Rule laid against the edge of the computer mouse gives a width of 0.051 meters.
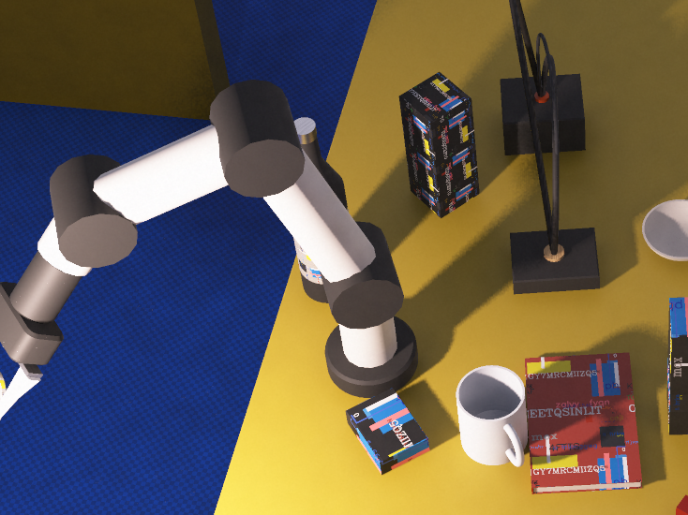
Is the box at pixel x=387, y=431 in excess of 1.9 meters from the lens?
Yes.
